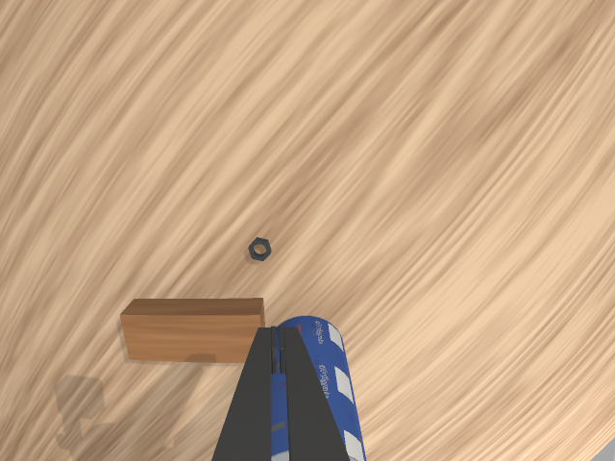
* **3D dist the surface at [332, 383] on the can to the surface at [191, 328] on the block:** 9.9 centimetres.
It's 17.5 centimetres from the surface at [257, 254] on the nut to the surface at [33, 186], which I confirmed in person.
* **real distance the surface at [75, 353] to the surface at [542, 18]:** 44.2 centimetres.
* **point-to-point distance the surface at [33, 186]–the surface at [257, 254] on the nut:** 17.5 centimetres.
